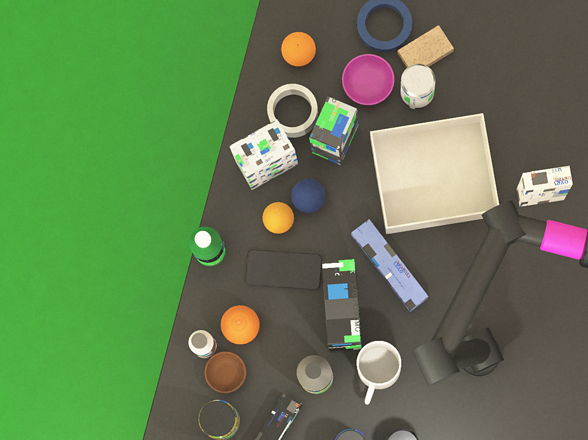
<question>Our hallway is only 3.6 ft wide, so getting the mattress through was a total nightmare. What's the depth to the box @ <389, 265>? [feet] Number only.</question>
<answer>12.6</answer>
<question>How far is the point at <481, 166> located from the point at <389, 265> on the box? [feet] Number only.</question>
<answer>0.9</answer>
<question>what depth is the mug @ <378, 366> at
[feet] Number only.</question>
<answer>12.7</answer>
